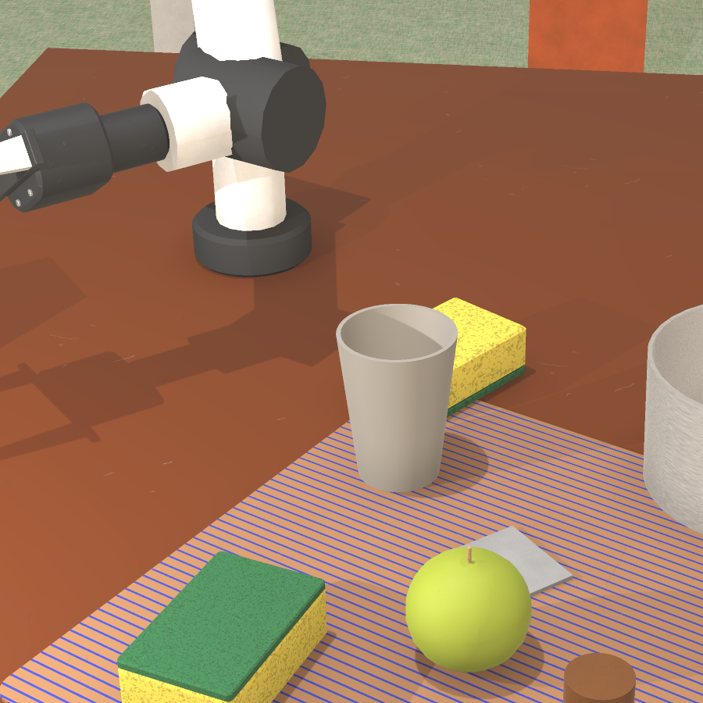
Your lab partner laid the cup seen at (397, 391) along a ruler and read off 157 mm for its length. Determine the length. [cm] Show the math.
True span ≈ 15.7 cm, as given
No estimate is needed, so the answer is 15.7 cm.
